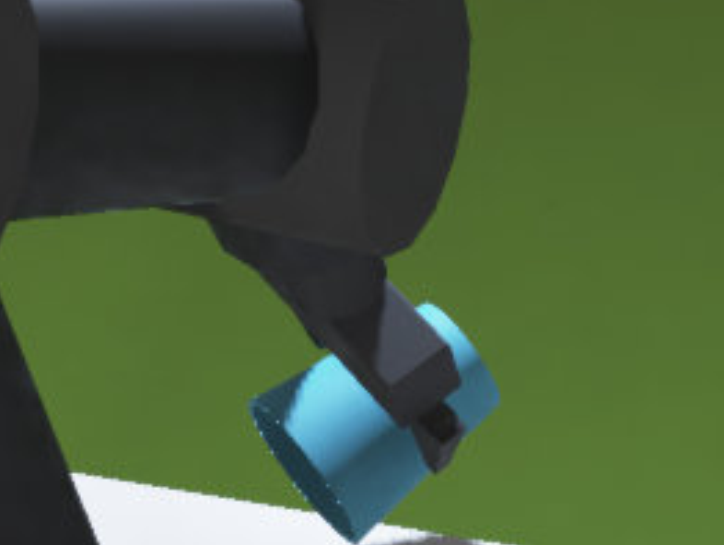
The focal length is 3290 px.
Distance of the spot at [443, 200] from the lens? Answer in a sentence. The spot at [443, 200] is at a depth of 275.5 centimetres.
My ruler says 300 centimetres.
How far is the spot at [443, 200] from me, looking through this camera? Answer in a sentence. Seen from the camera, the spot at [443, 200] lies at a depth of 300 centimetres.
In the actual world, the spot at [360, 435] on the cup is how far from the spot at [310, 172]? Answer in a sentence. The straight-line distance between the spot at [360, 435] on the cup and the spot at [310, 172] is 27.1 centimetres.
